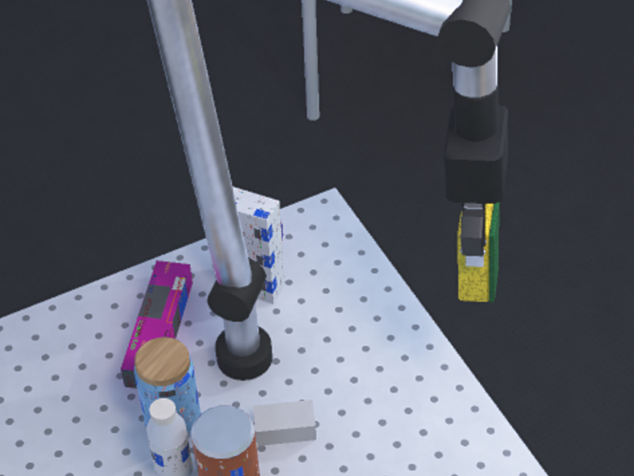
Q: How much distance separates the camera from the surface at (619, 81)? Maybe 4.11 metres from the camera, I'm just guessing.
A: About 3.18 metres.
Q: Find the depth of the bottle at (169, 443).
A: About 1.62 metres.
